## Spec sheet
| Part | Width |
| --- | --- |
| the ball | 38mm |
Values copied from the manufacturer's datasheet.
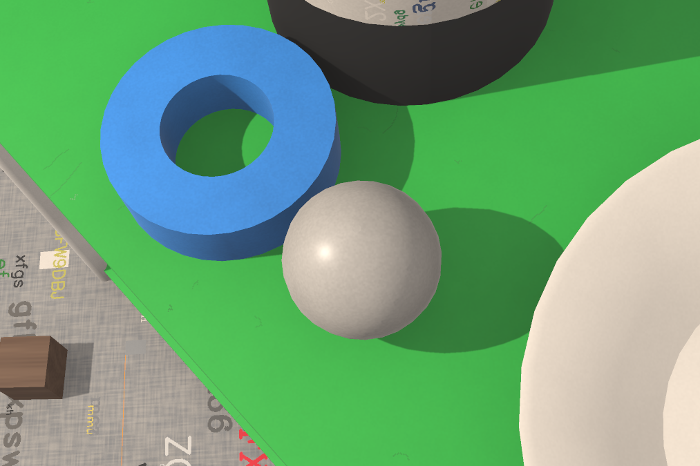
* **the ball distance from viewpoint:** 217mm.
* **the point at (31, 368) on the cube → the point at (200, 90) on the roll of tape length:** 351mm.
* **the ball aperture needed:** 38mm.
